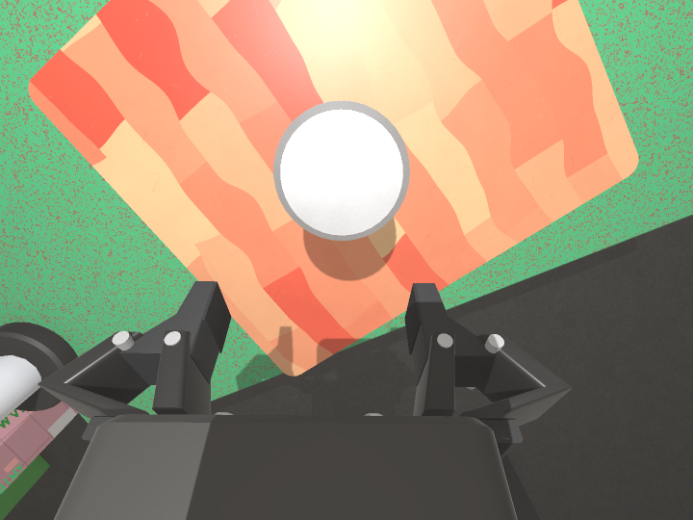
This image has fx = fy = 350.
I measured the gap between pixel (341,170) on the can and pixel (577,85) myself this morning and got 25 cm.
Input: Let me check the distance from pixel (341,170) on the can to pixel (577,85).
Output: 25 cm.
